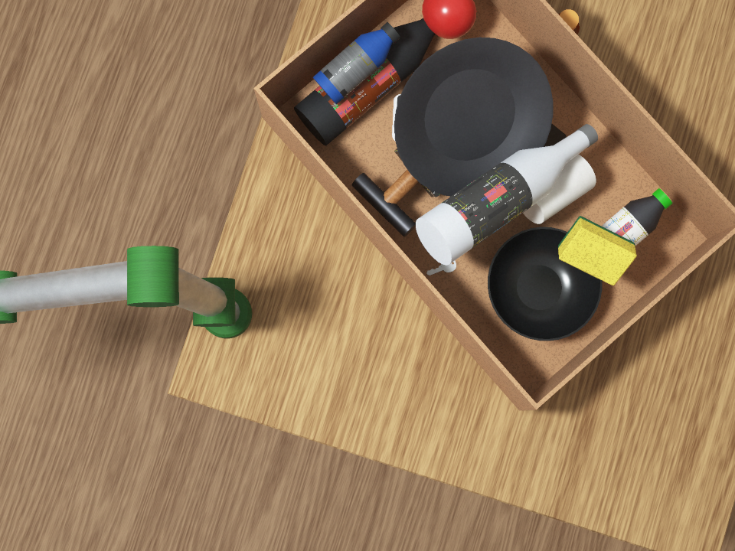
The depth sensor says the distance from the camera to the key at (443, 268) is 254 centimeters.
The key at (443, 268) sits 254 centimeters from the camera.
